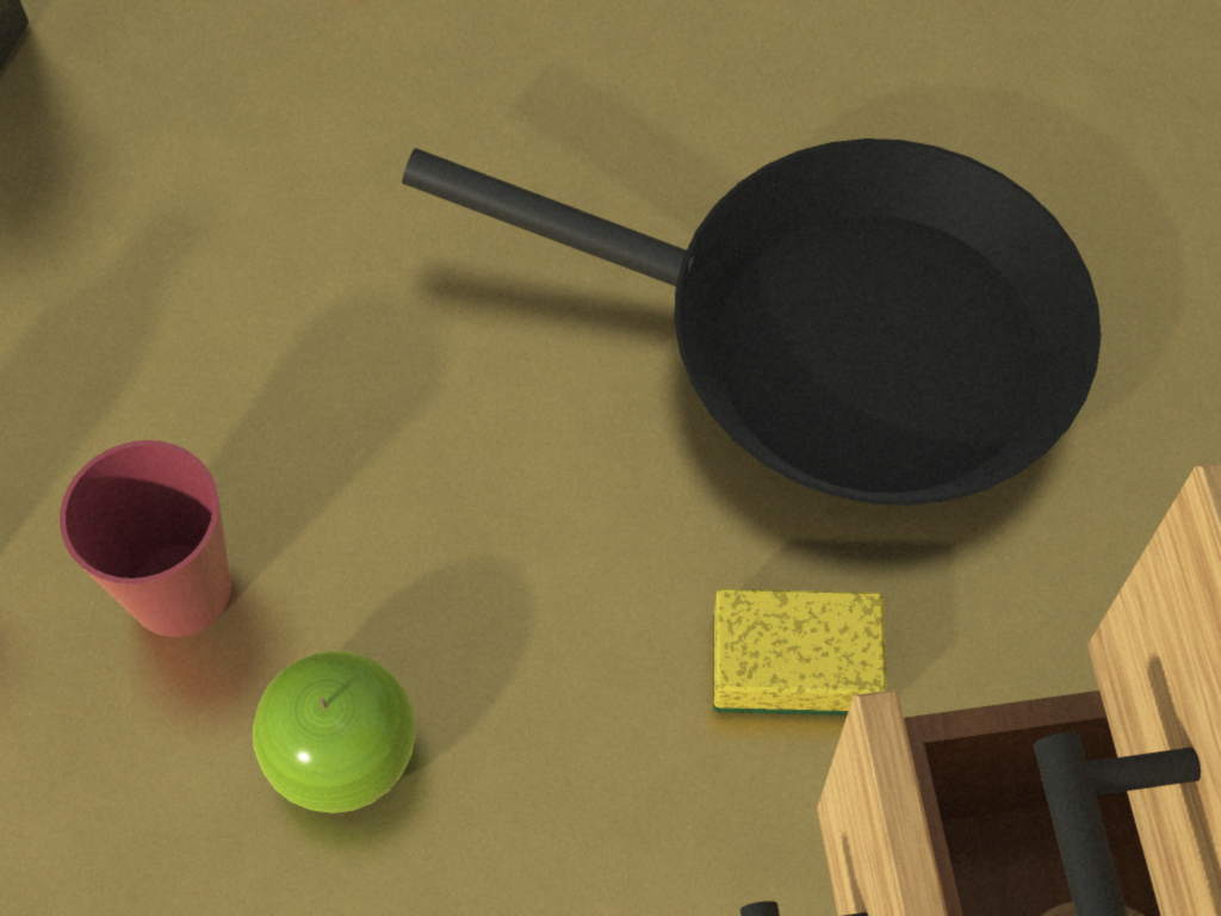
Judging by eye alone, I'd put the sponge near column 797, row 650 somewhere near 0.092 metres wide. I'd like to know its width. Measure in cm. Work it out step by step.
Depth ~ 101.0 cm
Edges: (714, 650), (885, 654)
Size in pixels = sqrt((885 - 714)**2 + (654 - 650)**2) = 171 px
Focal length ~ 1940 px
True size = depth * size in pixels / focal length = 101.0 * 171 / 1940 = 8.9 cm
